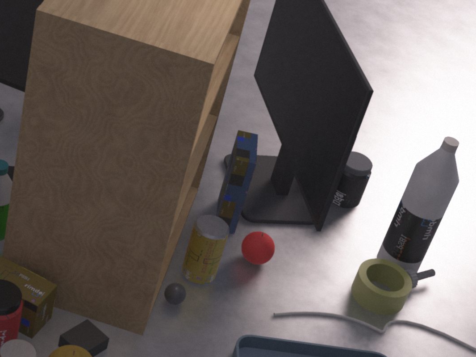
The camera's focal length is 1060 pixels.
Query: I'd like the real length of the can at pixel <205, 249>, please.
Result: 0.13 meters.
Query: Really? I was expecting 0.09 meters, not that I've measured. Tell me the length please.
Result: 0.13 meters.
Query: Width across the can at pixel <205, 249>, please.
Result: 0.07 meters.
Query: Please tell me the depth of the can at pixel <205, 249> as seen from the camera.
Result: 1.93 meters.
